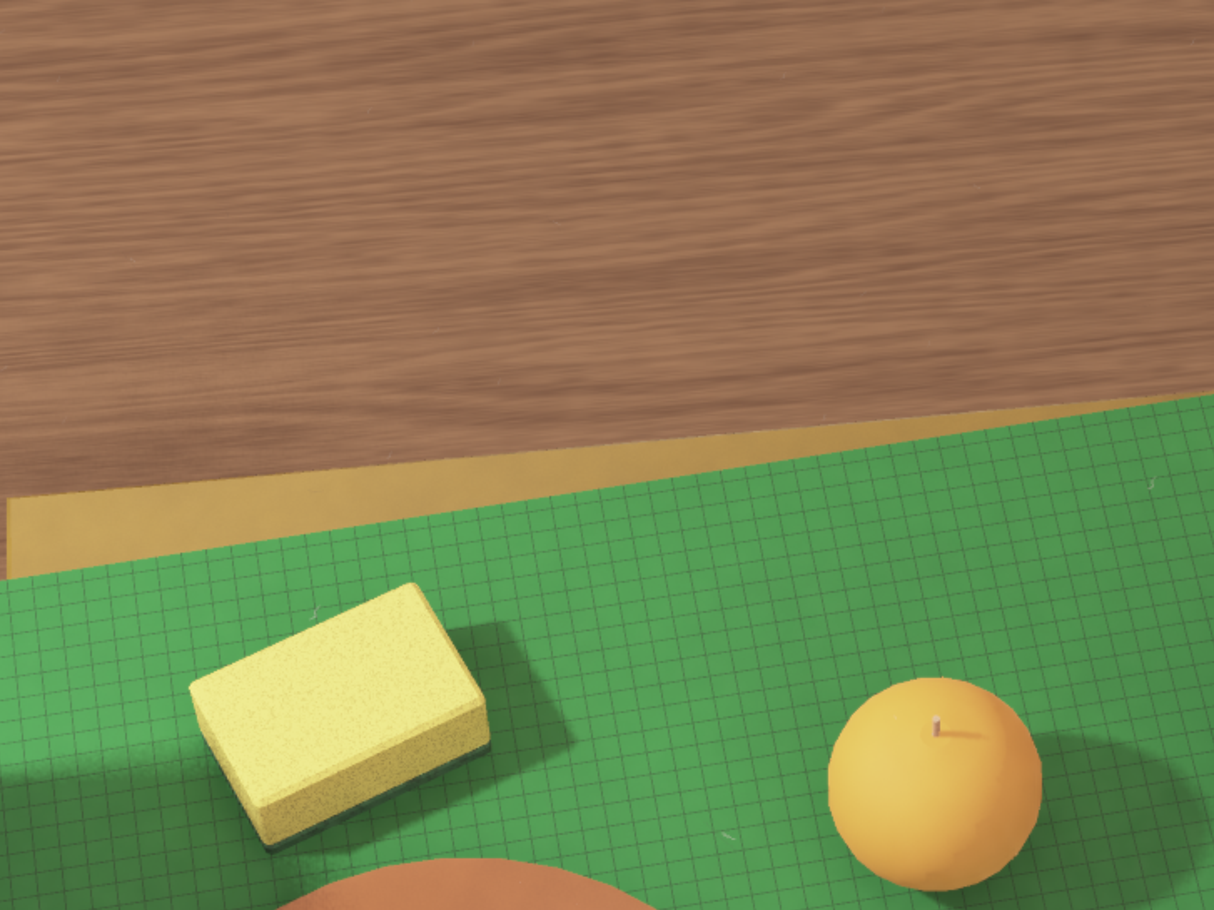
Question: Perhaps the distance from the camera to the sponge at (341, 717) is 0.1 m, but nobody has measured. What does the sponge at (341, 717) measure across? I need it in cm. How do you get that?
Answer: Depth ≈ 154.1 cm
Edges: (222, 773), (461, 660)
Size in the image = sqrt((461 - 222)^2 + (773 - 660)^2) = 264 px
Focal length ≈ 4510 px
Real size = depth * size in the image / focal length = 154.1 * 264 / 4510 = 9.0 cm
